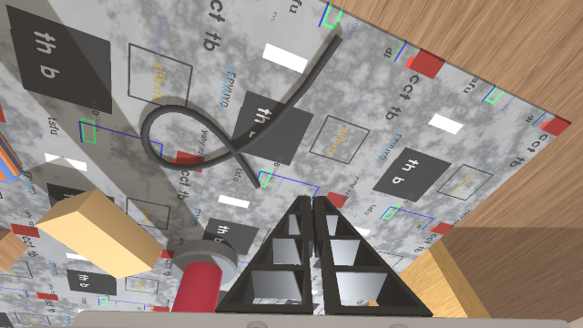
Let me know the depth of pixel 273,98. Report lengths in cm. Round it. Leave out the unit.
22

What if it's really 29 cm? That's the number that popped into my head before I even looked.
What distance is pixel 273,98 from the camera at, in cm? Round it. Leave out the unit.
22

